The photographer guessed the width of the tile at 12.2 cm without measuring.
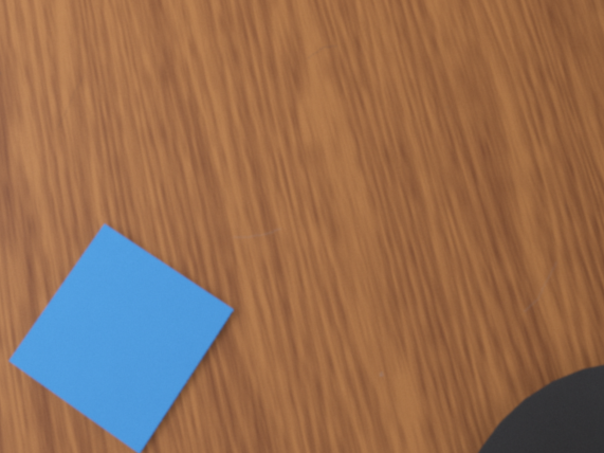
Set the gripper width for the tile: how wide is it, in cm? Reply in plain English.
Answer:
The tile has a width of 9.4 cm.
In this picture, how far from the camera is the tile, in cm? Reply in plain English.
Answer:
The tile sits 63 cm from the camera.
